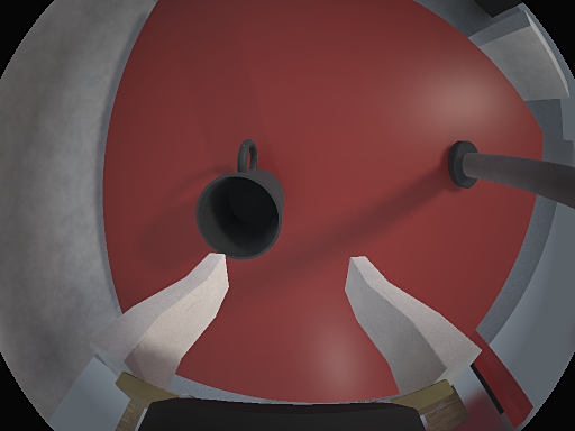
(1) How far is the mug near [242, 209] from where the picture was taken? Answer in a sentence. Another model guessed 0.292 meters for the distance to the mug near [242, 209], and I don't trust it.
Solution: The mug near [242, 209] is at a depth of 0.291 meters.
